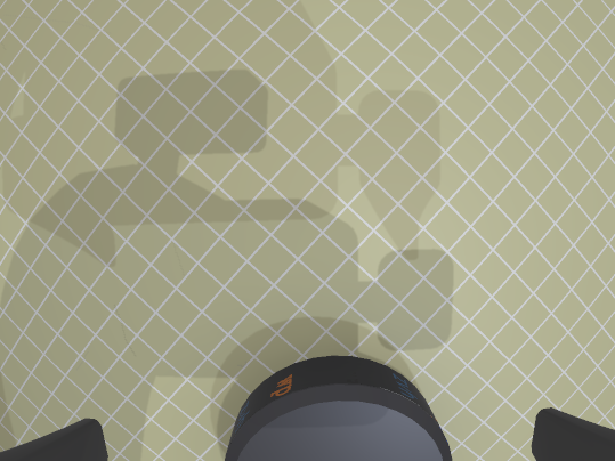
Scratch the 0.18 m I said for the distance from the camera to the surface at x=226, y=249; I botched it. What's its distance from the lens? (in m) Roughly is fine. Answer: 0.17
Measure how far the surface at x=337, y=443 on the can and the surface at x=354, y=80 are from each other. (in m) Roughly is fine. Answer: 0.13
